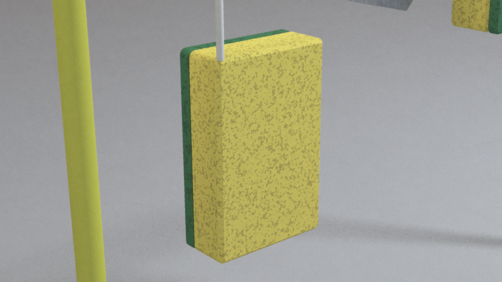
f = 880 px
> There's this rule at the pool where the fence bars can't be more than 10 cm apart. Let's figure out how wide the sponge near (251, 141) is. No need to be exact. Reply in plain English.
I'd put it at 7 cm.
